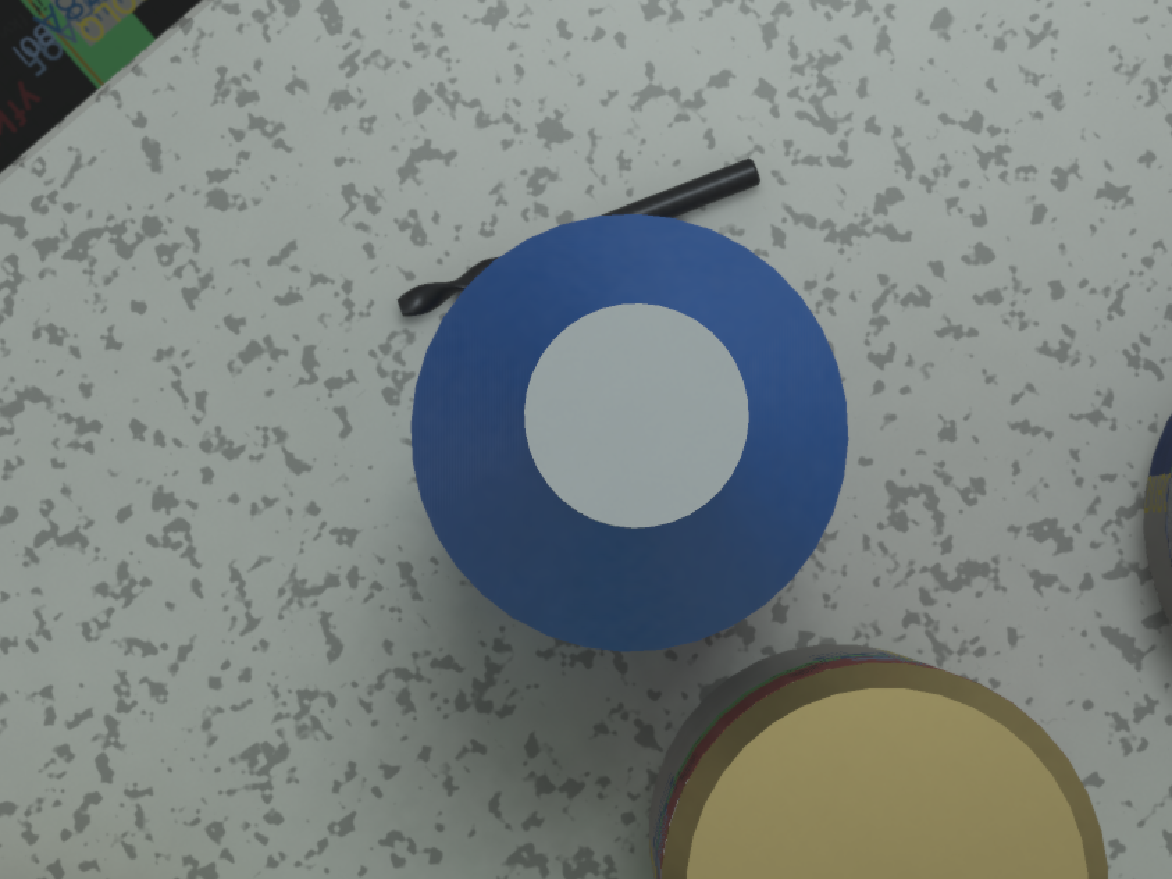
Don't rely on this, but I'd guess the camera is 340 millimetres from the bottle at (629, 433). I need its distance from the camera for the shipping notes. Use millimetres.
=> 439 millimetres.
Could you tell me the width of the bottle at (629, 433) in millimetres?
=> 66 millimetres.
